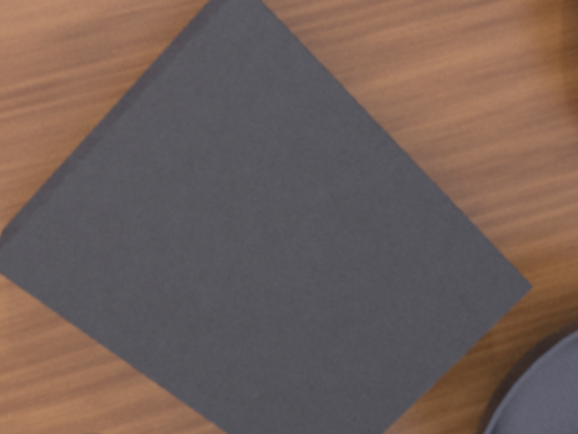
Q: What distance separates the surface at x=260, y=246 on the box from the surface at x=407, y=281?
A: About 6.7 cm.
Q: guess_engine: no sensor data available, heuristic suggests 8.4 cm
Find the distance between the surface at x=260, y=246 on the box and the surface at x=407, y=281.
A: About 6.7 cm.
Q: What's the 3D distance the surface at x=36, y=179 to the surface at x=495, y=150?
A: About 21 cm.
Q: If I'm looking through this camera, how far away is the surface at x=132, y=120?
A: About 23 cm.
